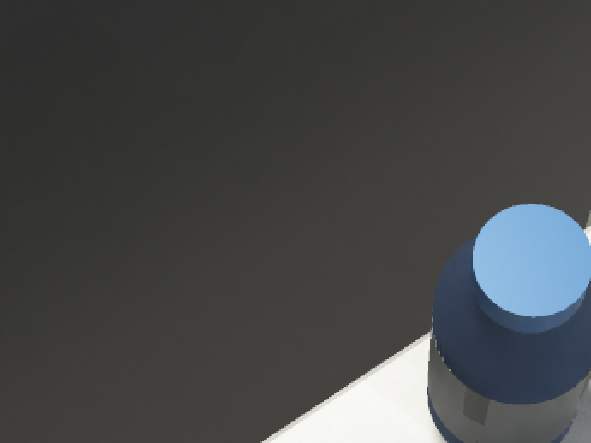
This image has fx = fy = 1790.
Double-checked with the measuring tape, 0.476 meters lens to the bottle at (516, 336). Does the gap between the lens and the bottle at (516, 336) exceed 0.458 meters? yes
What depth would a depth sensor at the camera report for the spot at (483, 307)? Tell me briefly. The camera is separated from the spot at (483, 307) by 0.471 meters.
